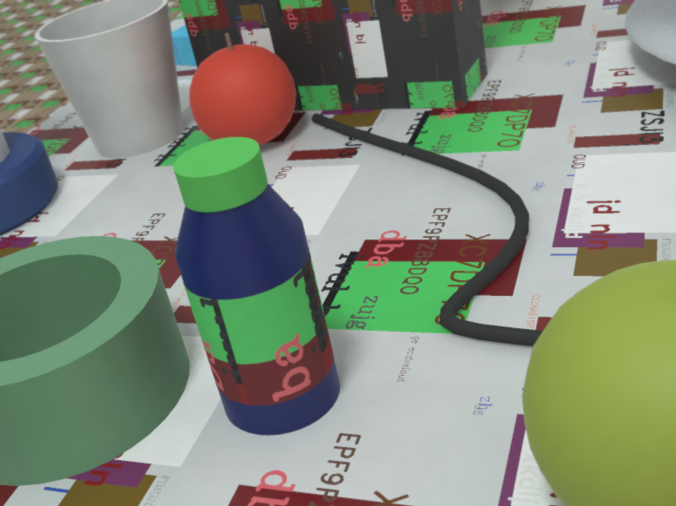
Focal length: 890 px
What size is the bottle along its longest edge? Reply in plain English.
Approximately 11.1 cm.
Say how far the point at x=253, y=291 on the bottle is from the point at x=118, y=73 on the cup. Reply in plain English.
About 31.2 cm, straight-line.
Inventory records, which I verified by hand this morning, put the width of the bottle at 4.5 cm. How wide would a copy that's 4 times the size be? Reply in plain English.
Going by the figure you gave, it's 18 cm.
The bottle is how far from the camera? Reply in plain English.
30 cm.
